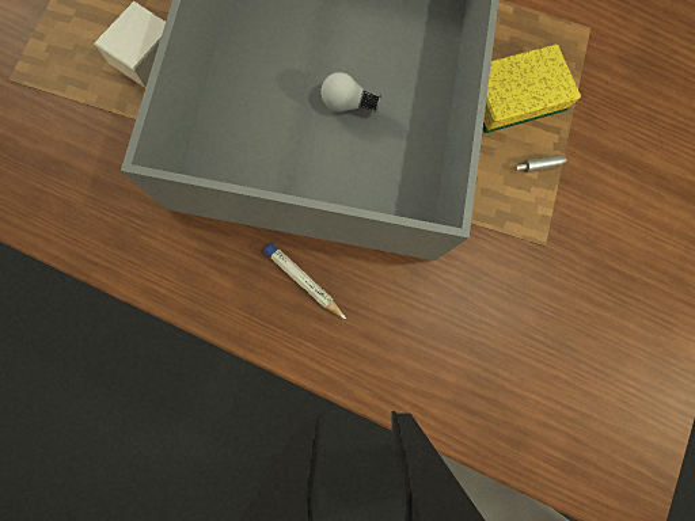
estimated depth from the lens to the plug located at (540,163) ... 388 mm
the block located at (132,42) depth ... 362 mm
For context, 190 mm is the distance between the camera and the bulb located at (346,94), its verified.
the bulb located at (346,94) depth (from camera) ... 190 mm
